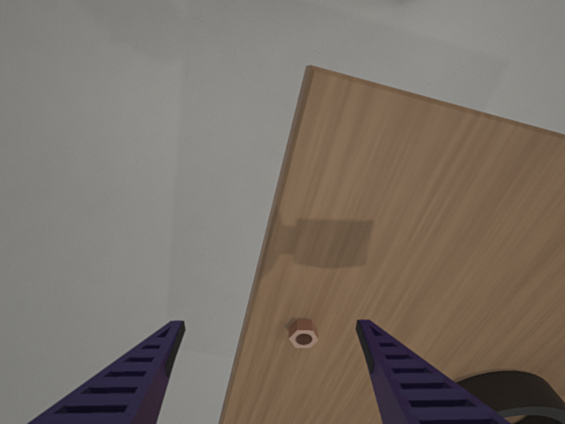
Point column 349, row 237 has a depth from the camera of 14.7 cm.
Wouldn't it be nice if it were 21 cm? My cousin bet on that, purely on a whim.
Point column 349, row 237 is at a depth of 14.7 cm.
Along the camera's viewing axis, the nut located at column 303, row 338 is 17.8 cm out.
